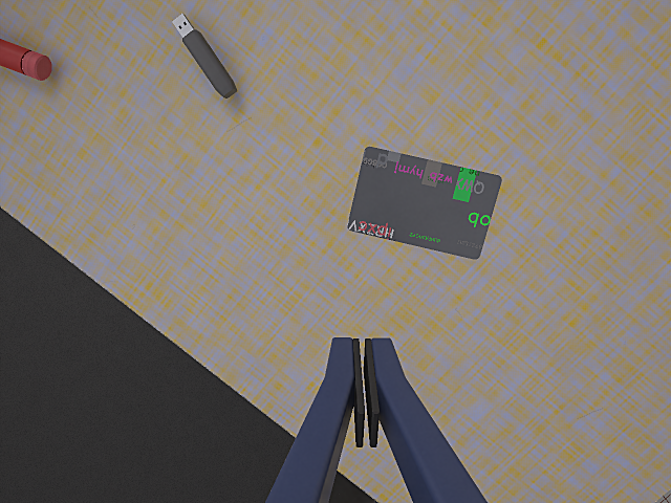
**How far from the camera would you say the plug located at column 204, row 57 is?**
Around 285 mm.

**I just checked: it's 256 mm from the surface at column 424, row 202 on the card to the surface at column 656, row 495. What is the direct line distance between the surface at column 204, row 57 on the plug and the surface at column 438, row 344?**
Around 231 mm.

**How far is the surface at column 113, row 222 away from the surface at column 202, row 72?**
Around 115 mm.

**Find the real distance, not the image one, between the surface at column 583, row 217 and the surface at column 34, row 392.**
Around 1426 mm.

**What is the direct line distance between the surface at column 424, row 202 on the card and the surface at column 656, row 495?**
256 mm.

